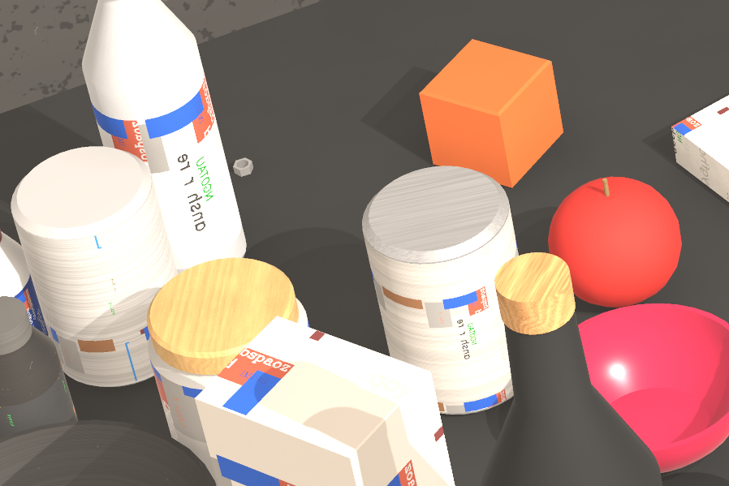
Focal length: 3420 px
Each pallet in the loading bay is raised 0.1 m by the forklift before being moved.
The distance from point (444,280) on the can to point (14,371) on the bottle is 0.2 m.
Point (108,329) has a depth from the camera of 1.8 m.
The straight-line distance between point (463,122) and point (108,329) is 0.2 m.
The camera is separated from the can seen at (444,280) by 1.7 m.
